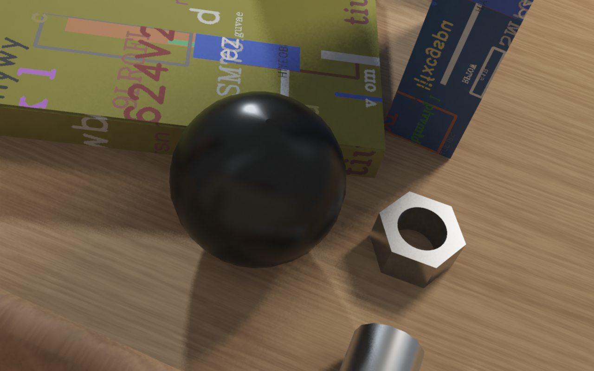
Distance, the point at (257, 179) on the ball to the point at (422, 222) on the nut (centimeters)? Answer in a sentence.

It's about 9.6 cm.

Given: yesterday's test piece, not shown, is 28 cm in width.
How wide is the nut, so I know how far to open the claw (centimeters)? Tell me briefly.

Something like 3.6 cm.

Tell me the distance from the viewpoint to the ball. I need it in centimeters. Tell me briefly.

Looks like 26 cm.

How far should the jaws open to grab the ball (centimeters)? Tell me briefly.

Close to 6.4 cm.

